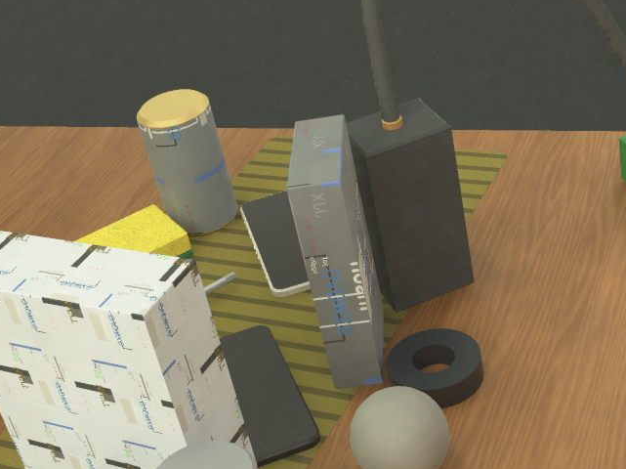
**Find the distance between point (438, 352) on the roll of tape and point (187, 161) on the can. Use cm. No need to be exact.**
31

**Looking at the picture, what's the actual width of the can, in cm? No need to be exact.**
6

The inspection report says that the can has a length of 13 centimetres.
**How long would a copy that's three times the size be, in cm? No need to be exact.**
39

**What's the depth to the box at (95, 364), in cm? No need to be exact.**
75

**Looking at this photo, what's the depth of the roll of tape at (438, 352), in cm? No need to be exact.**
92

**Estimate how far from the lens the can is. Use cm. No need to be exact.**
108

